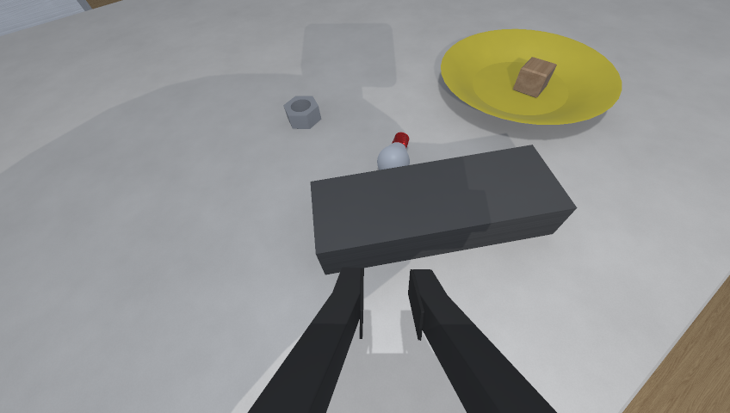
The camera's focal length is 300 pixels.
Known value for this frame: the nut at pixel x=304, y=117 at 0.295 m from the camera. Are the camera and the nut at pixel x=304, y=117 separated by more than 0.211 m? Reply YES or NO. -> YES
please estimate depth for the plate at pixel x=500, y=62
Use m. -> approx. 0.347 m
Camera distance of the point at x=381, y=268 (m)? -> approx. 0.215 m
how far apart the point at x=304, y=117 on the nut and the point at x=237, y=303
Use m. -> approx. 0.181 m
